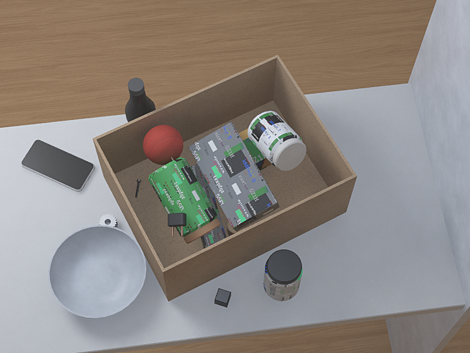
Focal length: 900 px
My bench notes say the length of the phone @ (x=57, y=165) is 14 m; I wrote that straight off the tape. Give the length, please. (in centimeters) Roughly 14 centimeters. The 14 m figure must have the wrong number or unit.
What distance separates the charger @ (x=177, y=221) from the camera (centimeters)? Roughly 165 centimeters.
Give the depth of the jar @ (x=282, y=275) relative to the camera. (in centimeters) Roughly 164 centimeters.
